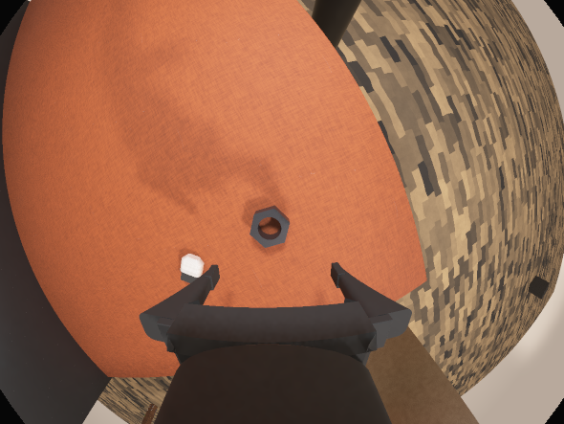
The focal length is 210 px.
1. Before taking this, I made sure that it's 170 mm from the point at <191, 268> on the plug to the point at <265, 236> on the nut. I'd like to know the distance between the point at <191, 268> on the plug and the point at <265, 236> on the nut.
170 mm
